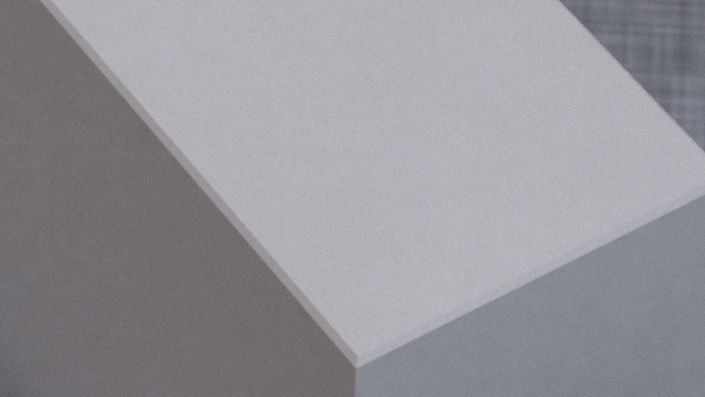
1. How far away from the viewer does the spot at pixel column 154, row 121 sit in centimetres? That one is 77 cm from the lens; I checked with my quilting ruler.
77
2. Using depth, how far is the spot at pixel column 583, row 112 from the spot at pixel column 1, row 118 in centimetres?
11.4
